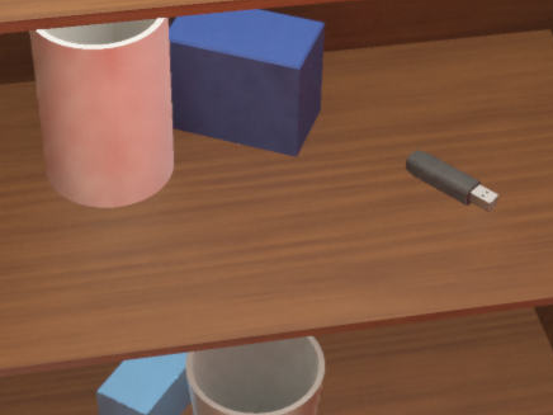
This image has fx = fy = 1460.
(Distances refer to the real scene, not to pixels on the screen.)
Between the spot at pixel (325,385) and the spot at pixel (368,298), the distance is 0.216 m.
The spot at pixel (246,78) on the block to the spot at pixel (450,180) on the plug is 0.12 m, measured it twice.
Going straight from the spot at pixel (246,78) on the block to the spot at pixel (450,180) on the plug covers 0.12 m.
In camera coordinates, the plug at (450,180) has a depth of 0.767 m.
